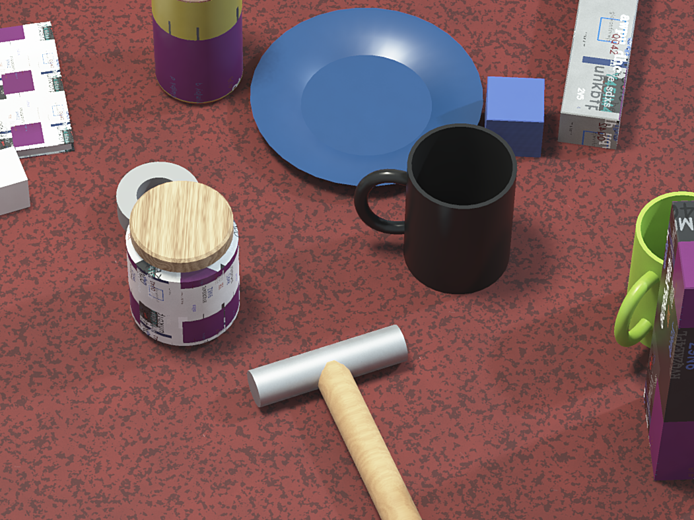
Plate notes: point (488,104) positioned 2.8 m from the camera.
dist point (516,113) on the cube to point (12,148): 0.43 m
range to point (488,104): 2.8 m
